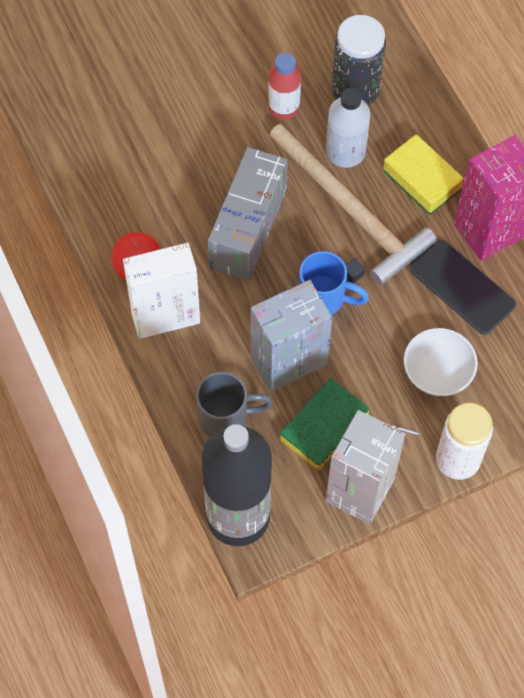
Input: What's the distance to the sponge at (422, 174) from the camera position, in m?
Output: About 2.4 meters
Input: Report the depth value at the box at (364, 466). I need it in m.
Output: About 2.05 meters
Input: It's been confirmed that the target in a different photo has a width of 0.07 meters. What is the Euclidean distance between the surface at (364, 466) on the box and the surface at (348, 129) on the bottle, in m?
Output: About 0.56 meters
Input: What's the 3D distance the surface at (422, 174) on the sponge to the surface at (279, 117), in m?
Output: About 0.25 meters
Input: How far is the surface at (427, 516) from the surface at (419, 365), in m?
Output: About 0.86 meters
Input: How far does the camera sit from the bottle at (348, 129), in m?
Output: About 2.35 meters
